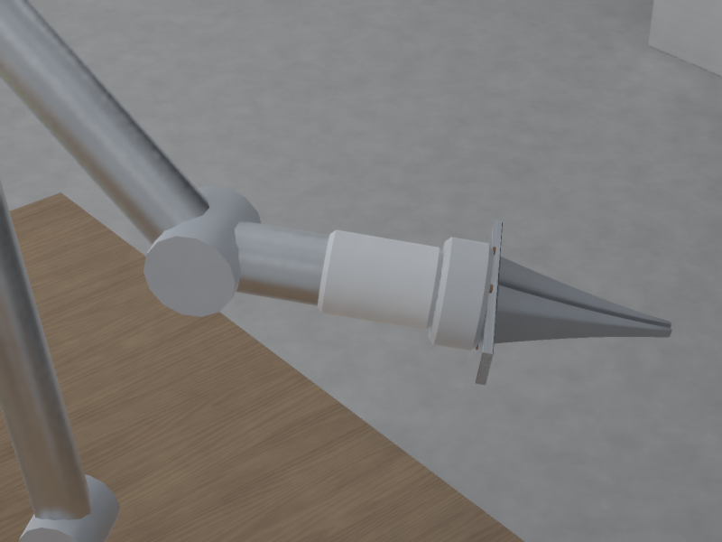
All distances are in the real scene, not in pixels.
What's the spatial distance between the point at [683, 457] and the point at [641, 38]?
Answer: 1603 millimetres or so.
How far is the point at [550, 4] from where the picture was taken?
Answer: That's 3834 millimetres.
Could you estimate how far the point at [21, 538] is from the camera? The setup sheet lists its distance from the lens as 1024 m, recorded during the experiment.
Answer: About 1024 millimetres, going by the photo. Is 1024 m a typo?
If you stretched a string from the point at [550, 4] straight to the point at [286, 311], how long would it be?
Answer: Approximately 1535 millimetres.
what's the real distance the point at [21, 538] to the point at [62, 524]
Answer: Approximately 33 millimetres.
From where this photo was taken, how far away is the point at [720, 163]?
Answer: It's 3135 millimetres away.
